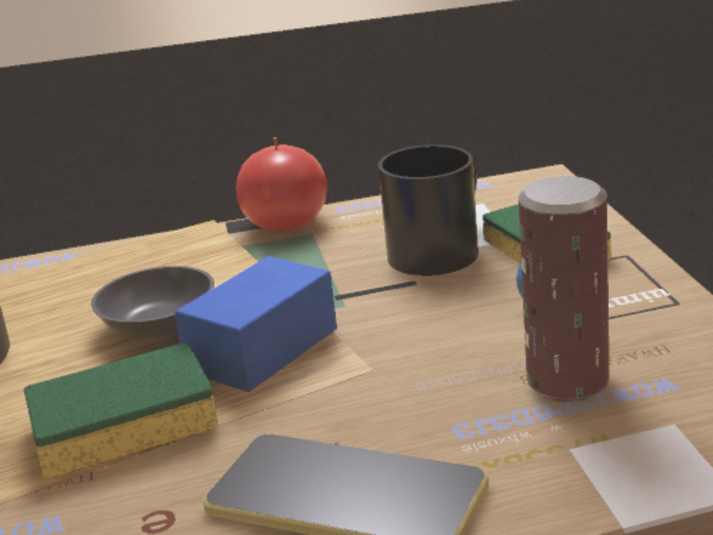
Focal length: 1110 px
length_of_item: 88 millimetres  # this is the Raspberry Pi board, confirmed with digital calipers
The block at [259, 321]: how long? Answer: approx. 105 millimetres
